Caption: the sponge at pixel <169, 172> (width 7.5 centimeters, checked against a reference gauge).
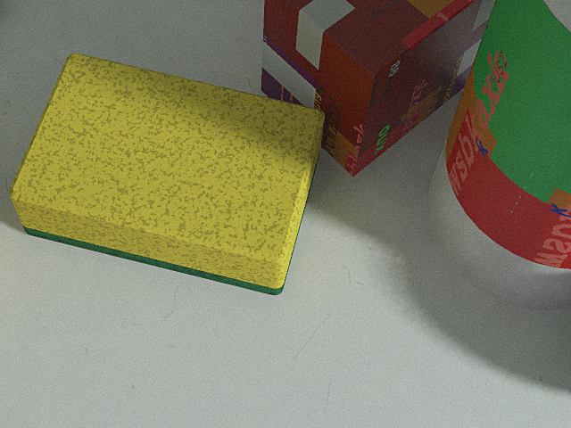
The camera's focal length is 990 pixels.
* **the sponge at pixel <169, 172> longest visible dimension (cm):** 10.7
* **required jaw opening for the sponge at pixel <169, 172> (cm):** 7.5
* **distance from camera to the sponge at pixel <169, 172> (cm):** 37.1
